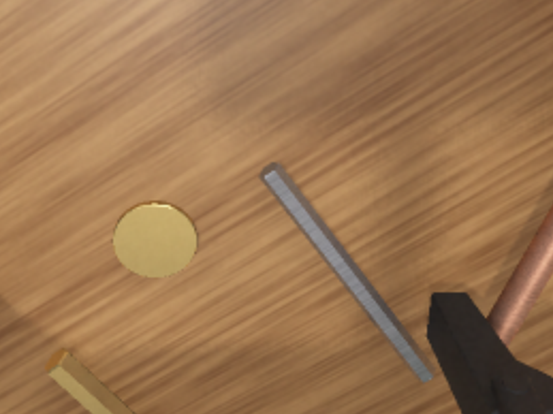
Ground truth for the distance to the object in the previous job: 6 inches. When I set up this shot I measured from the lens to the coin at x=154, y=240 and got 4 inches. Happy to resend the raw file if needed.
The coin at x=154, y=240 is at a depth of 4 inches.
